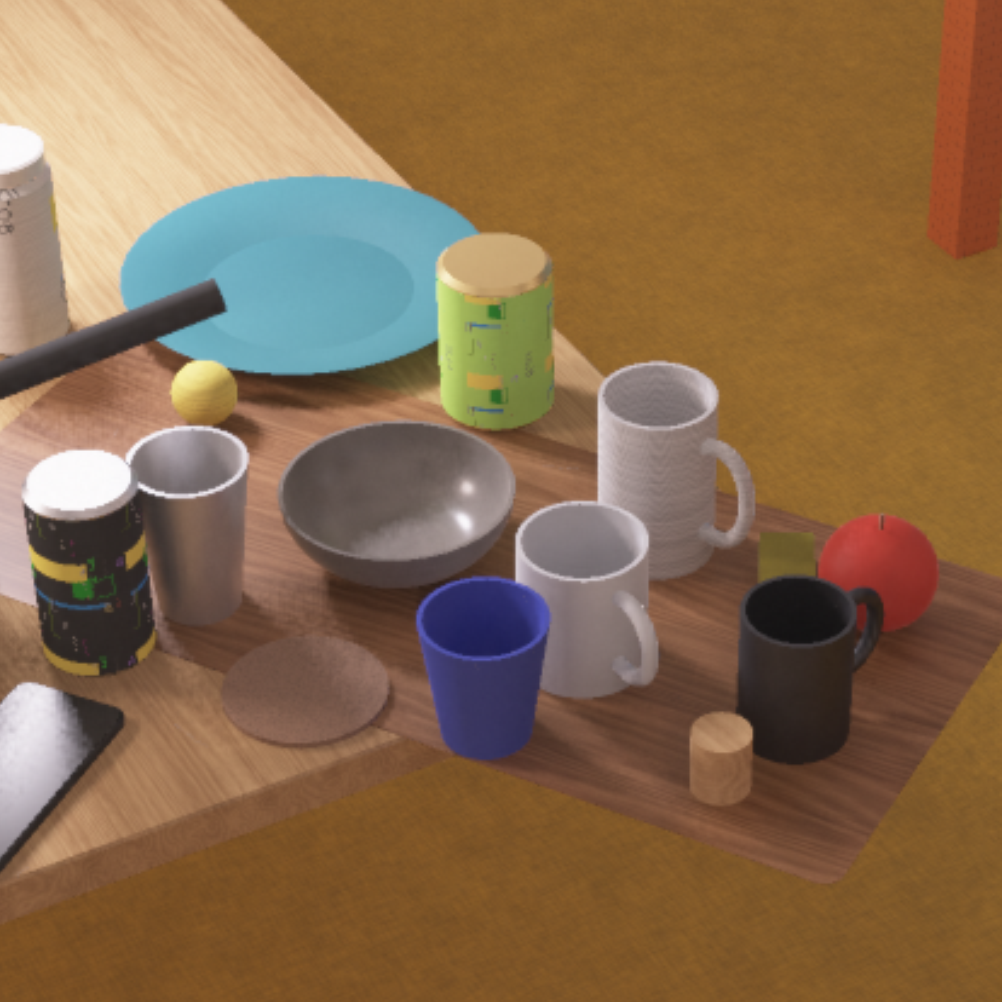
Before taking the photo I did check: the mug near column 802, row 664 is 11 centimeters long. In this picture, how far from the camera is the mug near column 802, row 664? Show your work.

Real span ~ 11.0 cm, as given
Endpoints: (795, 762), (816, 577)
Span in the image = sqrt((816 - 795)**2 + (762 - 577)**2) = 186 px
Focal length ~ 3090 px
Depth = focal length * real span / span in the image = 3090 * 11.0 / 186 = 182.7 cm
